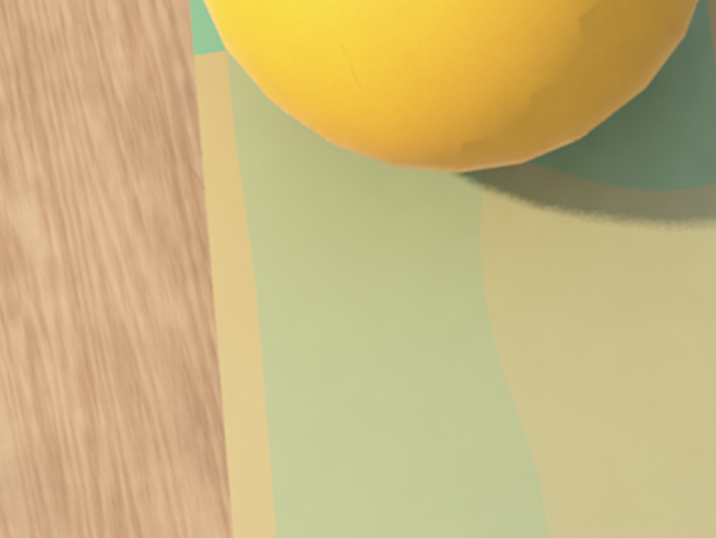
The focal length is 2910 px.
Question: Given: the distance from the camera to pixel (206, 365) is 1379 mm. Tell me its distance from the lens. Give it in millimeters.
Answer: 1379

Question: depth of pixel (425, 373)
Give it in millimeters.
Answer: 439

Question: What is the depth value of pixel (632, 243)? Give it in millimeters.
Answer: 444

